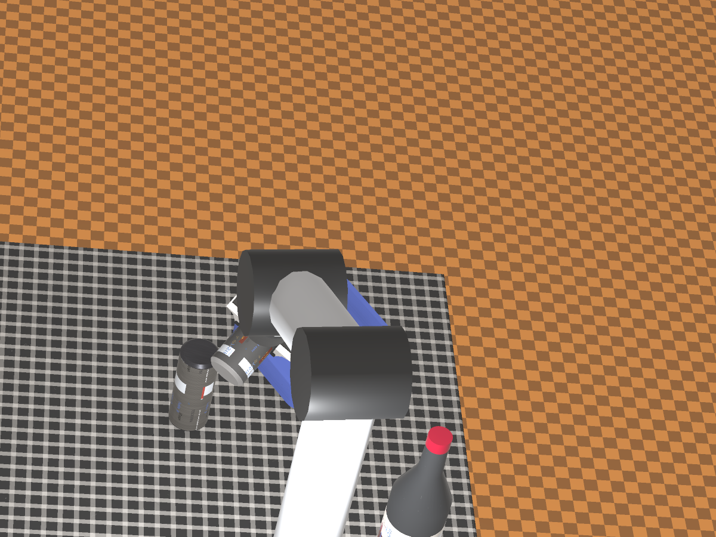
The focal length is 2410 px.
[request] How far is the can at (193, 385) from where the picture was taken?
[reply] 10.3 feet
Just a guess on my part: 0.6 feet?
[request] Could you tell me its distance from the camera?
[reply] 10.3 feet
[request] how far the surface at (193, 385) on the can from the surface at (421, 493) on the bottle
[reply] 1.3 feet
